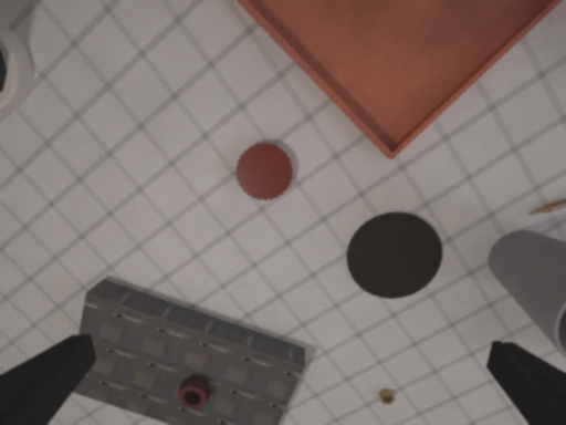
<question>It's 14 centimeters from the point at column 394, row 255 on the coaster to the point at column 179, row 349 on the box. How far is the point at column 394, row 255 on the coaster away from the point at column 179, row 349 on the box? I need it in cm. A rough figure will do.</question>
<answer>14 centimeters</answer>
